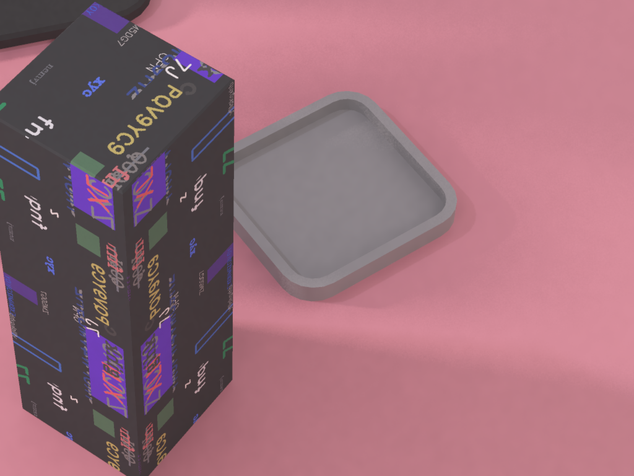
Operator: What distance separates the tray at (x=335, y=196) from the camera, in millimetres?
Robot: Approximately 1013 mm.
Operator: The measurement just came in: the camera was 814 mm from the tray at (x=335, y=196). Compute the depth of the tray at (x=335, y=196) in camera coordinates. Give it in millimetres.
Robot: 814 mm.
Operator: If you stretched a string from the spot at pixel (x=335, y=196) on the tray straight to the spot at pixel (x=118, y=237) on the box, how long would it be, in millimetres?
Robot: Approximately 203 mm.
